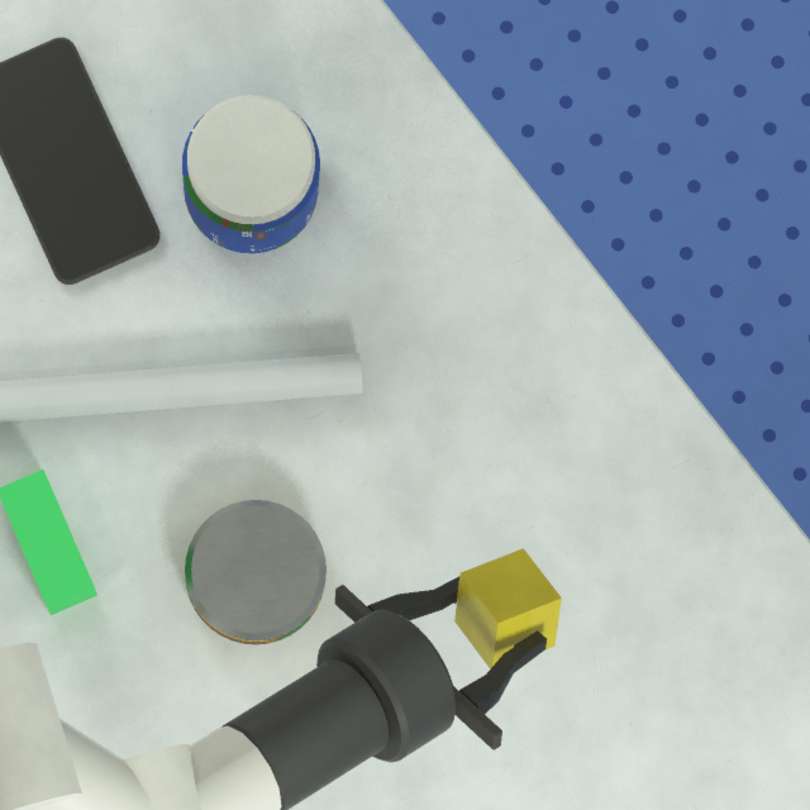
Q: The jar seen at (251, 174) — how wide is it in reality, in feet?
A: 0.3 ft.
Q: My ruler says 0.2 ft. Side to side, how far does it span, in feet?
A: 0.2 ft.
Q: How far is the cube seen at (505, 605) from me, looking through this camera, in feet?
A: 5.7 ft.
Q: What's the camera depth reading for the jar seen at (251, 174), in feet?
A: 6.2 ft.
